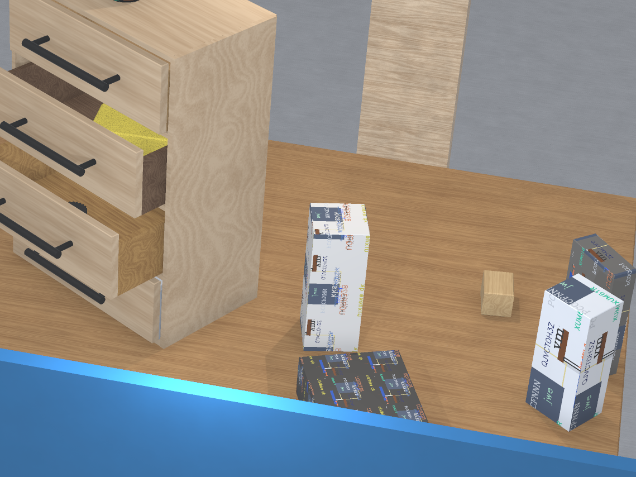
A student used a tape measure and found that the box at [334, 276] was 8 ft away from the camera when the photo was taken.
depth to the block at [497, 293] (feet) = 8
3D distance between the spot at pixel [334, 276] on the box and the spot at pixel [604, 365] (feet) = 1
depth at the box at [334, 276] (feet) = 8
